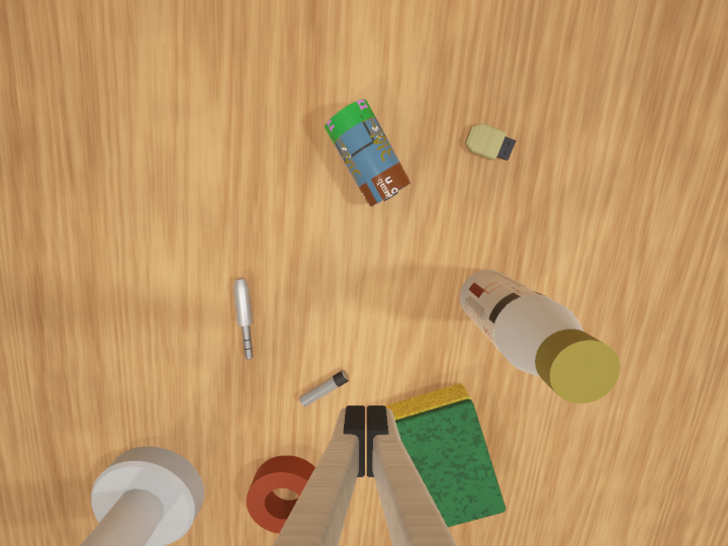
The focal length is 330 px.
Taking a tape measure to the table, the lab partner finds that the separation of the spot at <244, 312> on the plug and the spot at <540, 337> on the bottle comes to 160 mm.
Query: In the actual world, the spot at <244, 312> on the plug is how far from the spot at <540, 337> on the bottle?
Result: 160 mm
